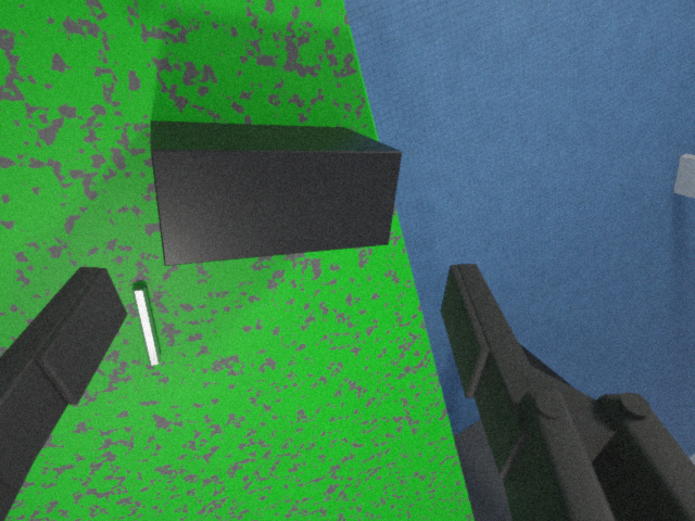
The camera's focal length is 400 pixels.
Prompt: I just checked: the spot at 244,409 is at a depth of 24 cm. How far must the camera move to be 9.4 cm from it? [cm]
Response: 14.6 cm

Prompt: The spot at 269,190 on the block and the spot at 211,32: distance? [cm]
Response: about 7.1 cm

